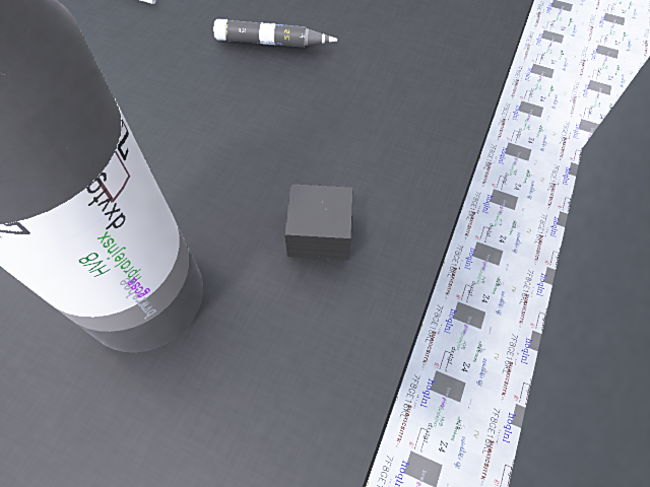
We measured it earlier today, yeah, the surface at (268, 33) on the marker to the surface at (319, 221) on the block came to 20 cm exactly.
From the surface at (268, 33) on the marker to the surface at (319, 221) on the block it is 20 cm.
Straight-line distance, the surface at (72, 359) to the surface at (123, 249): 12 cm.
